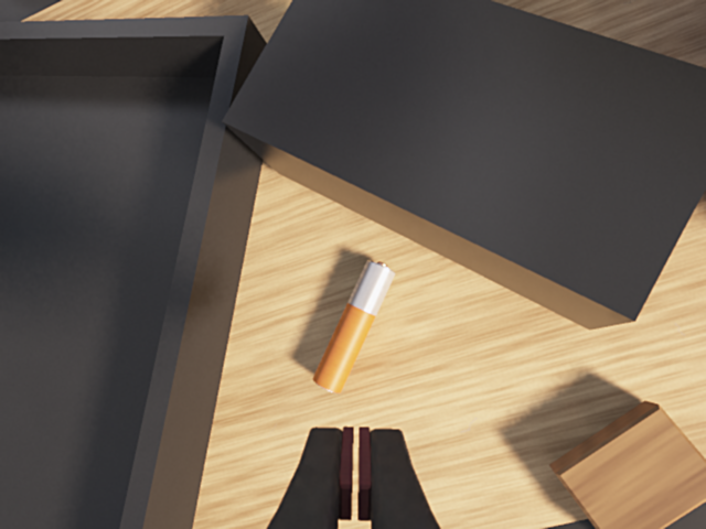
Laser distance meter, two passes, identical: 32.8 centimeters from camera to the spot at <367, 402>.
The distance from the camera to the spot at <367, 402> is 32.8 centimeters.
